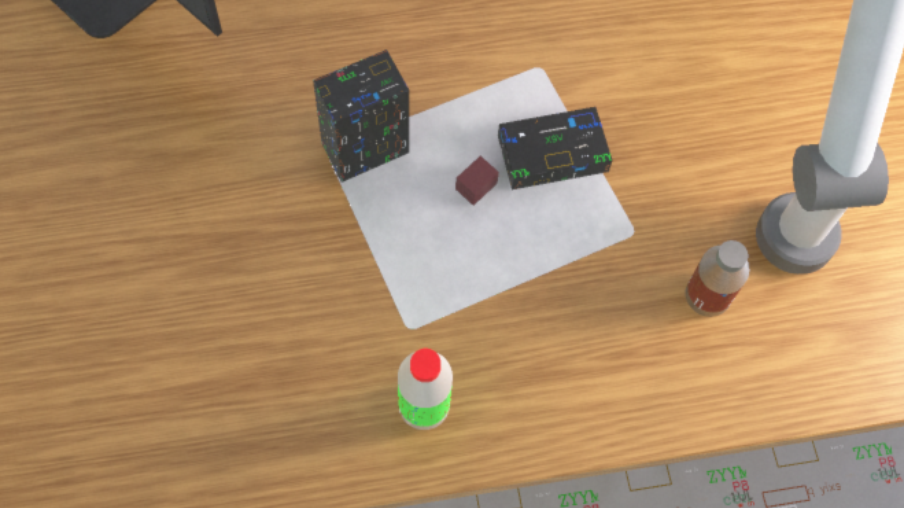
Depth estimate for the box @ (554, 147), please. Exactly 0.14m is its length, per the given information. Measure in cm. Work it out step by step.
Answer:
True span = 14.0 cm (given)
Edges: (504, 157), (605, 138)
Span in pixels = sqrt((605 - 504)^2 + (157 - 138)^2) = 103 px
Focal length ≈ 1250 px
Distance = focal length * true span / span in pixels = 1250 * 14.0 / 103 = 169.9 cm
